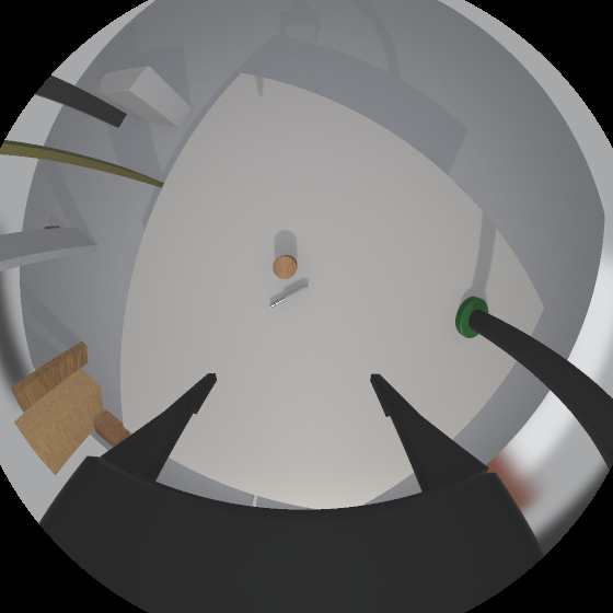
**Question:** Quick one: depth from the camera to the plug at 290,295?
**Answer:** Approximately 35 cm

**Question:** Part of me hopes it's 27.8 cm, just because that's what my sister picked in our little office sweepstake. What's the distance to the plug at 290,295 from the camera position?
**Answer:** Approximately 35 cm

